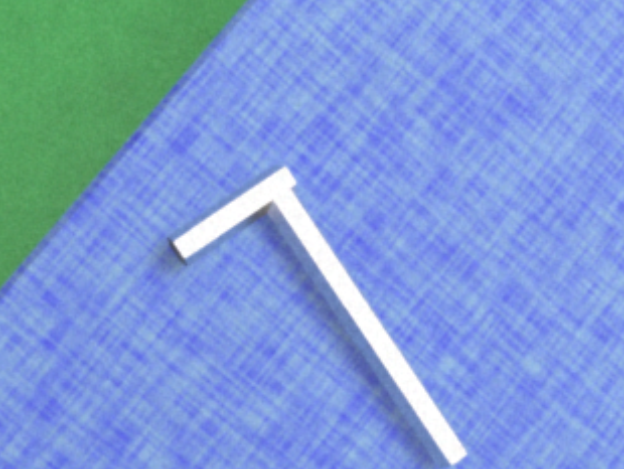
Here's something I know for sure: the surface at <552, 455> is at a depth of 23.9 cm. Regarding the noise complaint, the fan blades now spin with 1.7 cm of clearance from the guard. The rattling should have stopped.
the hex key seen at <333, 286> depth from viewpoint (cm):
22.4
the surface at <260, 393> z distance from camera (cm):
22.3
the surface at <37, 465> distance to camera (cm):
20.9
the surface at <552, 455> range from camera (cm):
23.9
